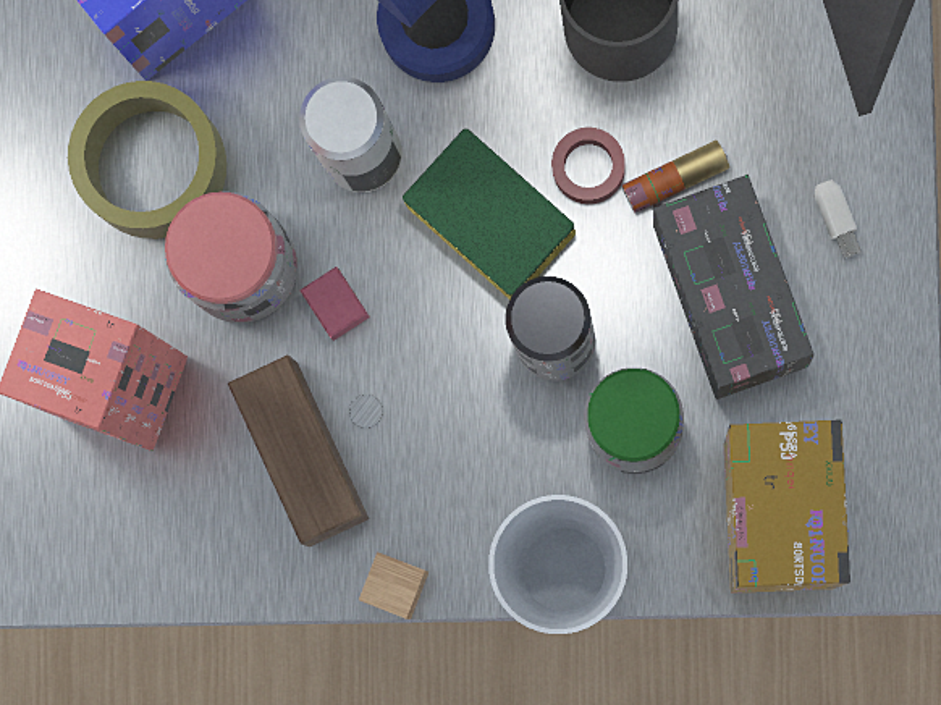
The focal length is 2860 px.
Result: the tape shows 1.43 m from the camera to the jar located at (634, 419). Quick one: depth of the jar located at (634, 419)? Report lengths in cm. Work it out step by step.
Distance = 143.0 cm (your figure)
Answer: 143.0 cm
